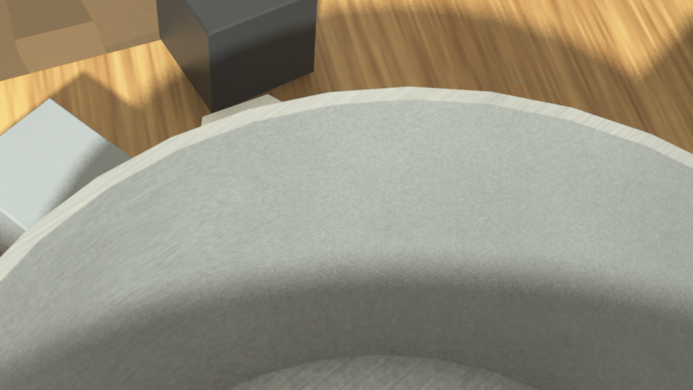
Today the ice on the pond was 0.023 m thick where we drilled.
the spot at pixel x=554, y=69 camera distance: 0.355 m.
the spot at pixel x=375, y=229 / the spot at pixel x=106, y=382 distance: 0.062 m.
